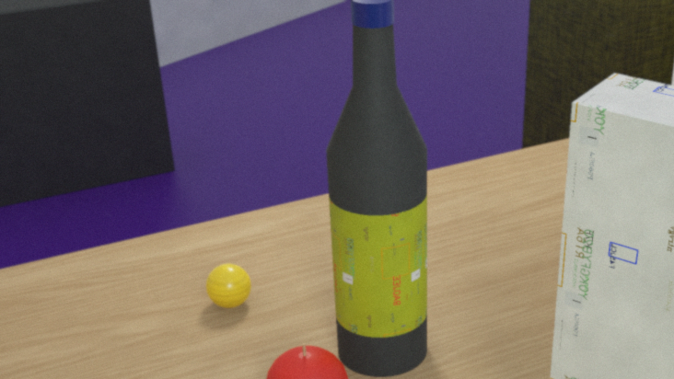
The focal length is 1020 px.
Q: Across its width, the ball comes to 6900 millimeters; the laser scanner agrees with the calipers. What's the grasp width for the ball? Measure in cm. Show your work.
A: 6900 millimeters can't be right, so I'll go by the picture.
Depth ≈ 90.4 cm
Opposite edges: (206, 286), (250, 286)
Size in the image = 250 − 206 = 44 px
Physical size = depth × size in the image ÷ focal length = 90.4 × 44 ÷ 1020 = 3.9 cm
